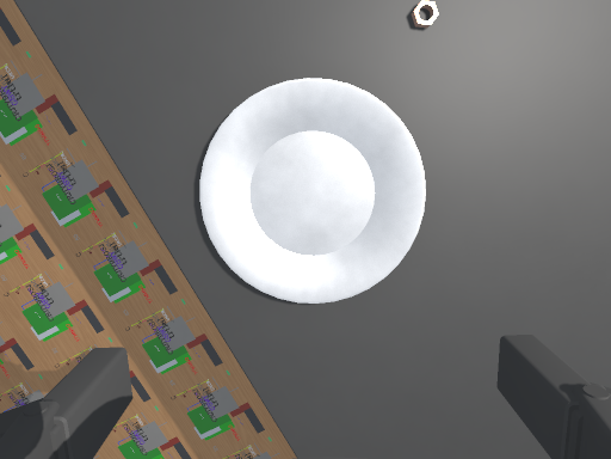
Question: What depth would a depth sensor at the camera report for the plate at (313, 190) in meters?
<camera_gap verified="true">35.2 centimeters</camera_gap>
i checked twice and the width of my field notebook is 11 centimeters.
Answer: 0.352

